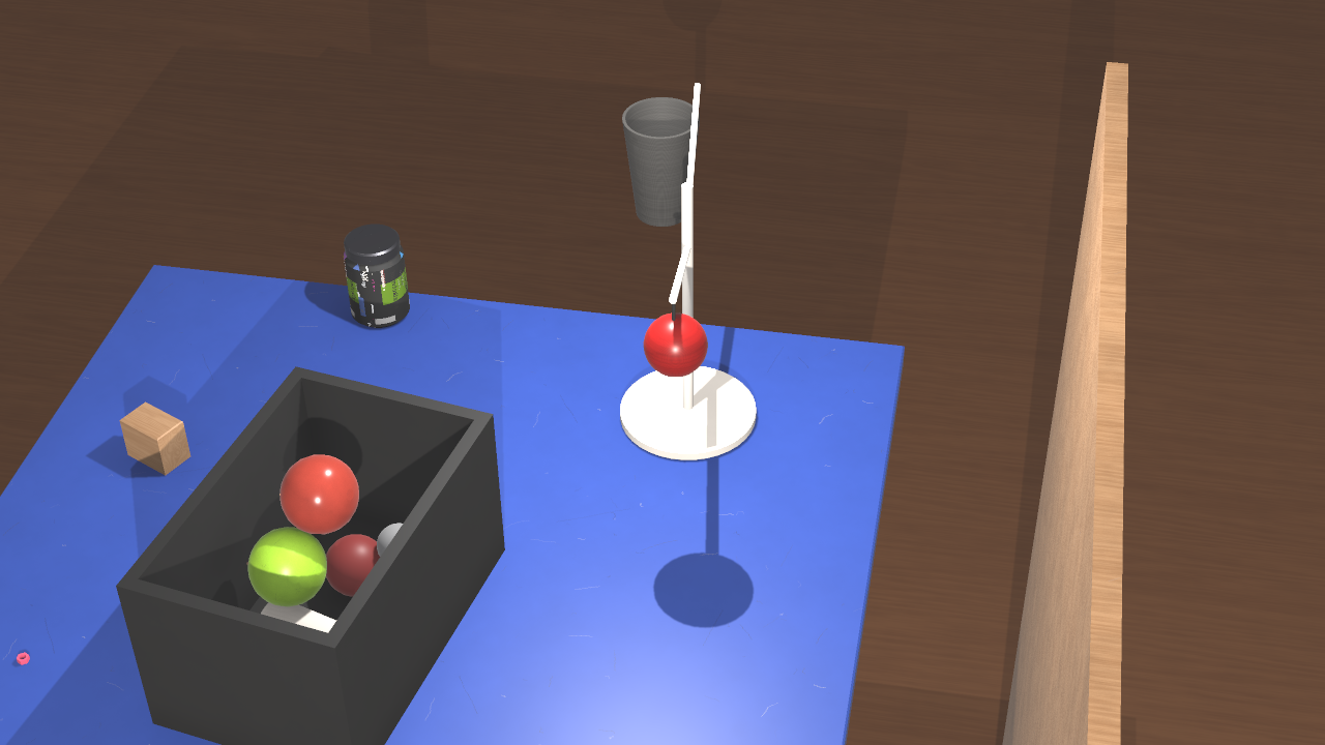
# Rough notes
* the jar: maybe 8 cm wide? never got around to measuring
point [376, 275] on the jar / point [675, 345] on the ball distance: 50 cm
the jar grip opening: 6 cm
